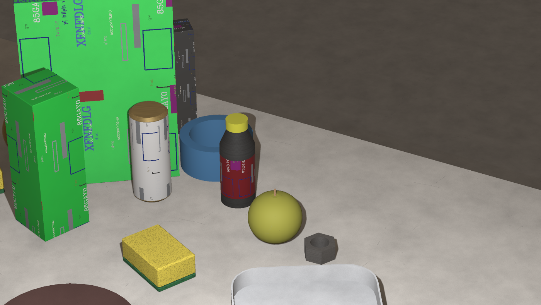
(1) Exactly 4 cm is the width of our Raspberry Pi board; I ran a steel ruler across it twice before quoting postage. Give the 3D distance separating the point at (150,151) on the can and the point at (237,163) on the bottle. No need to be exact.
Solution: 12 cm.
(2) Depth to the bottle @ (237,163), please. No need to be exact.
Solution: 212 cm.
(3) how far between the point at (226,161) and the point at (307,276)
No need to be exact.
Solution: 22 cm.
